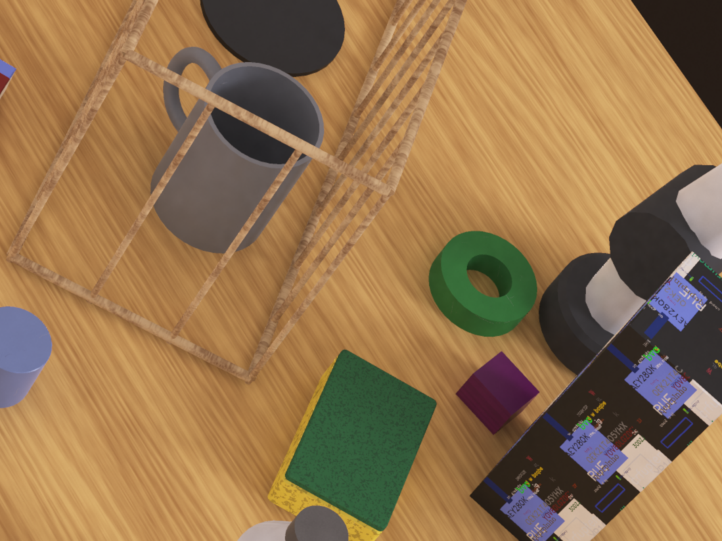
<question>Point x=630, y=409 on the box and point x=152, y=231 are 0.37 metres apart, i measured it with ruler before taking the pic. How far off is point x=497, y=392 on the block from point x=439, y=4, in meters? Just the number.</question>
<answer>0.37</answer>
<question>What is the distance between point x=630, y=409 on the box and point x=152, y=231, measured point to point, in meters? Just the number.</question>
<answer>0.37</answer>
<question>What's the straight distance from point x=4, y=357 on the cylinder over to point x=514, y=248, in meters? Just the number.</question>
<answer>0.43</answer>
